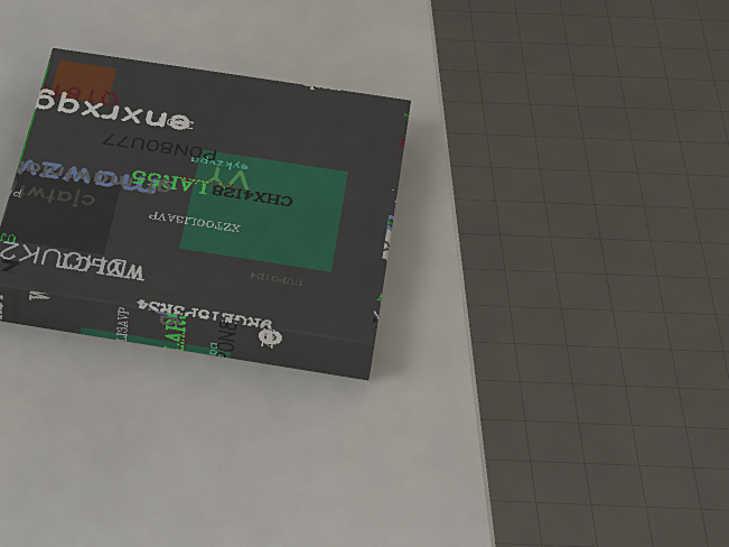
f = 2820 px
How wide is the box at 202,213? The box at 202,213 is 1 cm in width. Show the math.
1 cm can't be right, so I'll go by the picture.
Distance ≈ 108.9 cm
Edge pixels: (13, 180), (388, 240)
Span in pixels = √((388 − 13)² + (240 − 180)²) = 380 px
True span = distance × span in pixels ÷ focal length = 108.9 × 380 ÷ 2820 = 14.7 cm
